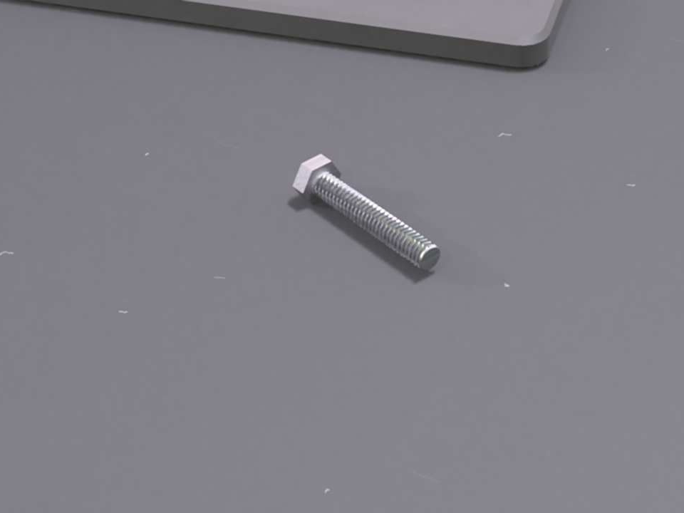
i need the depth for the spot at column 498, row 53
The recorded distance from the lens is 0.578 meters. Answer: 0.578 meters
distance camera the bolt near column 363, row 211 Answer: approximately 0.515 meters
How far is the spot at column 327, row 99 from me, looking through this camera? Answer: approximately 0.571 meters
